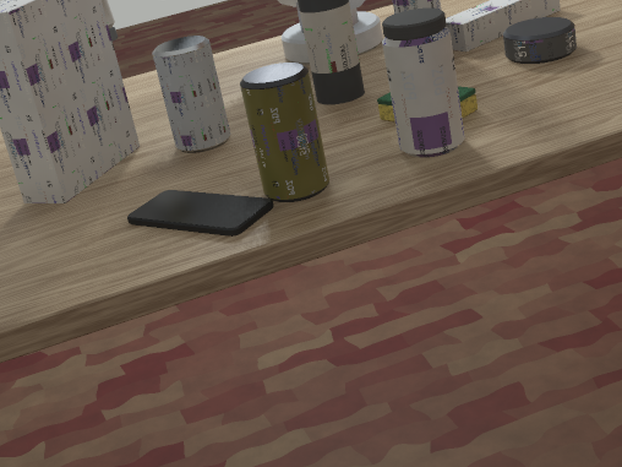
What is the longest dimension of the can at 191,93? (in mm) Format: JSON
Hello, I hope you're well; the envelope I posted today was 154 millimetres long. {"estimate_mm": 130}
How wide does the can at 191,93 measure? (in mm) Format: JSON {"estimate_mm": 65}
